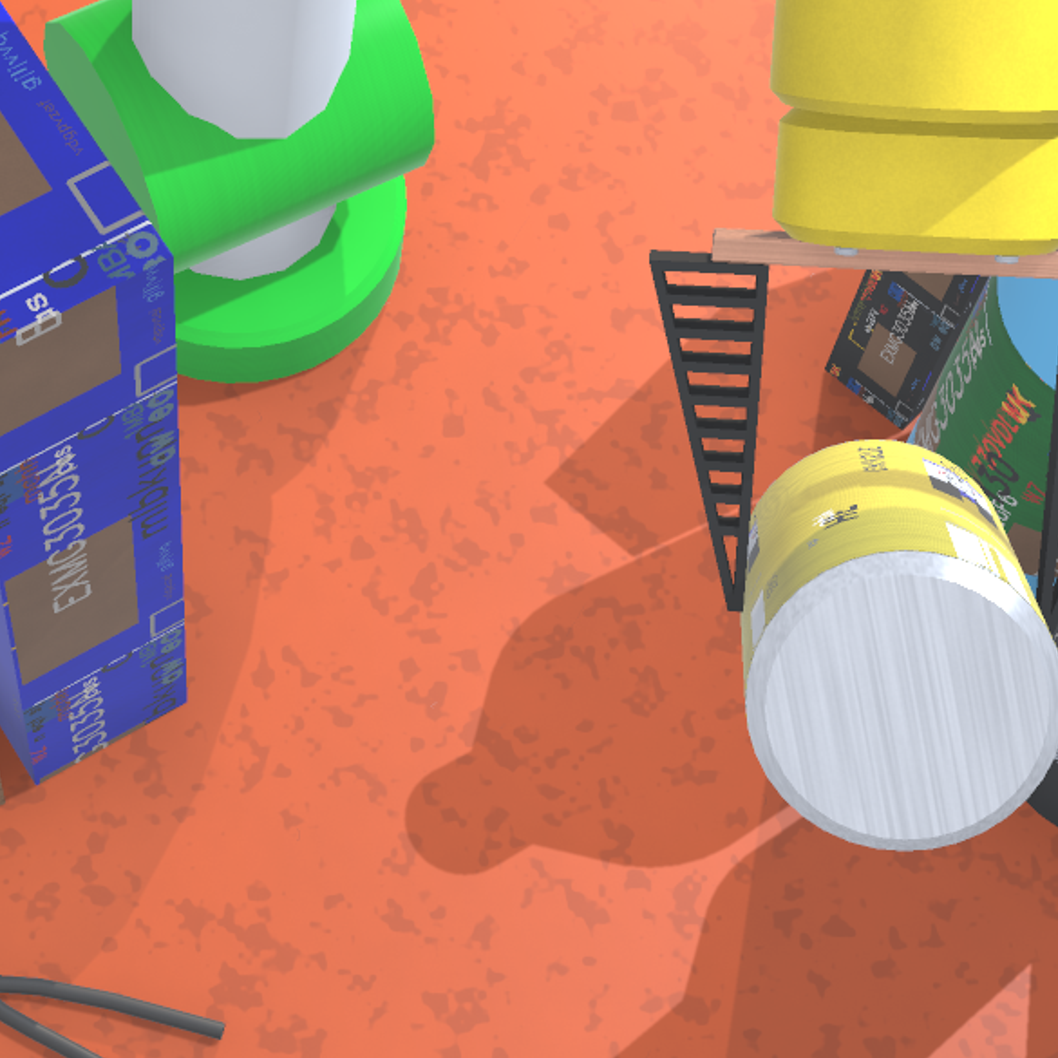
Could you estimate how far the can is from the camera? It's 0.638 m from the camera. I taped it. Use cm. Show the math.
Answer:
Distance from the camera ≈ 63.8 cm (your figure)
No estimate is needed, so the answer is 63.8 cm.
